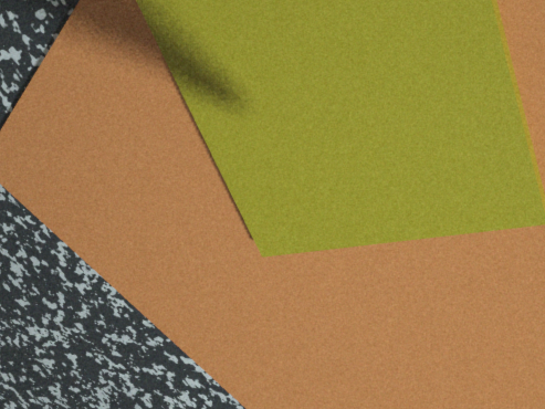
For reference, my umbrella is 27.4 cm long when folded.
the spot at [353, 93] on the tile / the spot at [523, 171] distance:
5.7 cm
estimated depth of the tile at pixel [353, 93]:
20 cm
